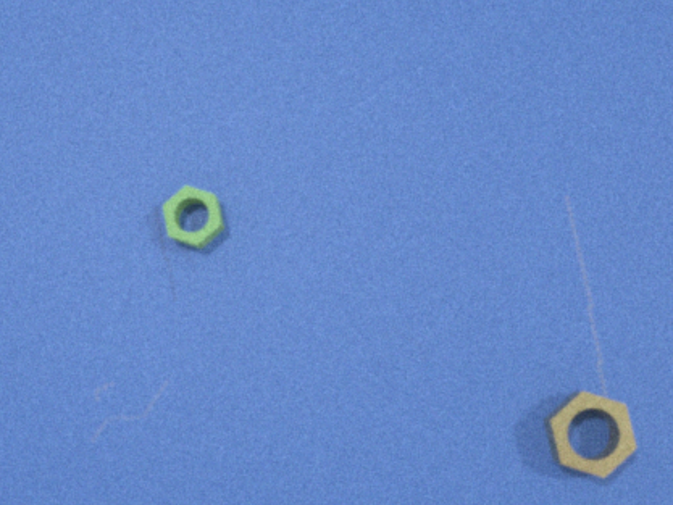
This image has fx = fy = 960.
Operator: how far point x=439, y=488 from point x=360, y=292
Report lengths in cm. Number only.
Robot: 3.7
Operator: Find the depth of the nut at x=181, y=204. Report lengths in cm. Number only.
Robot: 17.2
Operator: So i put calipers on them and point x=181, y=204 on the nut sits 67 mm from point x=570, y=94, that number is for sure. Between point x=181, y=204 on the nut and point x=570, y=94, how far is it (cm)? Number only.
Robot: 6.7
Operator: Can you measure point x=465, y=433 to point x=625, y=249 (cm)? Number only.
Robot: 4
